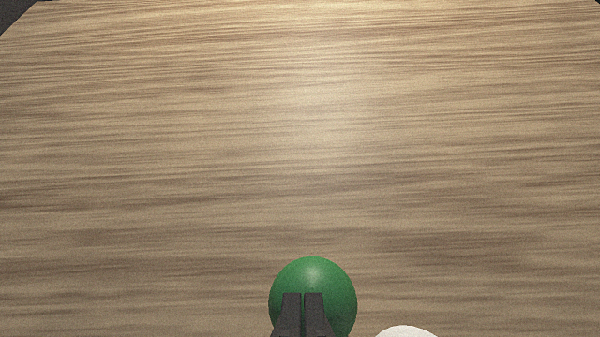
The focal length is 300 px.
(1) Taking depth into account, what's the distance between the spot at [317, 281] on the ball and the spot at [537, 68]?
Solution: 11.5 inches
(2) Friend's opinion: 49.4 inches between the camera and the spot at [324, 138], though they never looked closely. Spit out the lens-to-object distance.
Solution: 9.4 inches
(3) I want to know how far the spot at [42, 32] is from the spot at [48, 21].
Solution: 1.1 inches
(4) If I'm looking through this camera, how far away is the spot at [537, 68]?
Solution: 10.9 inches
